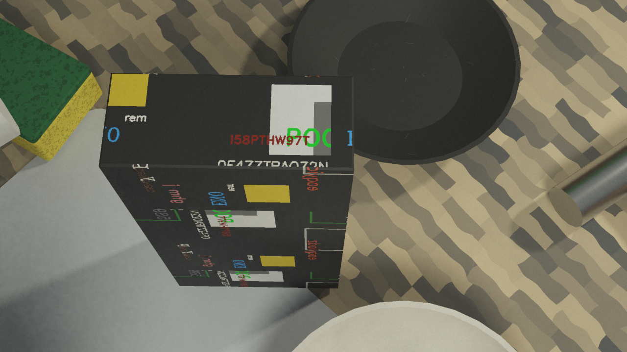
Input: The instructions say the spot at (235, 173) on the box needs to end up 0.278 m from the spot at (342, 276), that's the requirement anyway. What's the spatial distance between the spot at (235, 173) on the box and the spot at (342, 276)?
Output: 0.181 m
